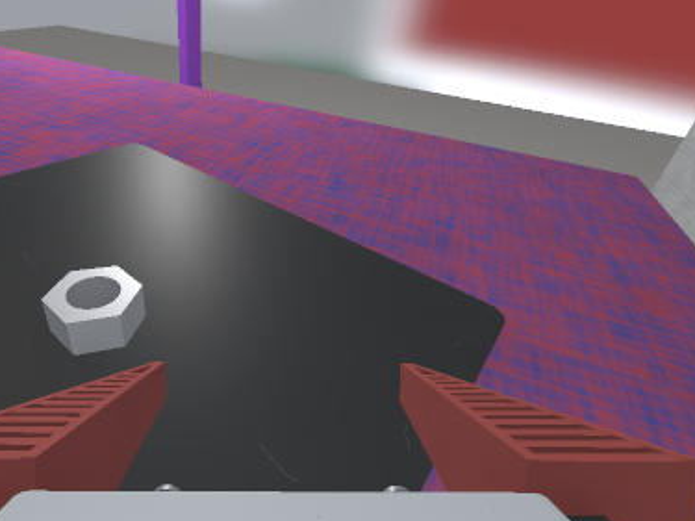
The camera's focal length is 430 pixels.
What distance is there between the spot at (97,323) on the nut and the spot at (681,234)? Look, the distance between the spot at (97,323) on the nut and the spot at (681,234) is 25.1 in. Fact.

25.1 in

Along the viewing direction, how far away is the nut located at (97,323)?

9.7 in

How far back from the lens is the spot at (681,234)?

22.6 in

